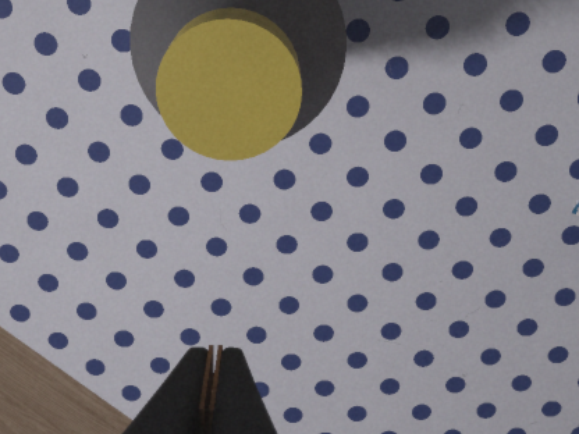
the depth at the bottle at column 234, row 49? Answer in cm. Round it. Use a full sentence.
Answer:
Along the camera's viewing axis, the bottle at column 234, row 49 is 15 cm out.
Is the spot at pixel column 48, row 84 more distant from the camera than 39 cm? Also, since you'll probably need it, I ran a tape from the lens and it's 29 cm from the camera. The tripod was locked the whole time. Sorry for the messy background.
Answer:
no
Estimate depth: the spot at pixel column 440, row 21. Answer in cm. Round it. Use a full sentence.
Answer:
Along the camera's viewing axis, the spot at pixel column 440, row 21 is 28 cm out.
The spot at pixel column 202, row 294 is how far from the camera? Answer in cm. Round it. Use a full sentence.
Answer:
The range from the camera to the spot at pixel column 202, row 294 is 33 cm.
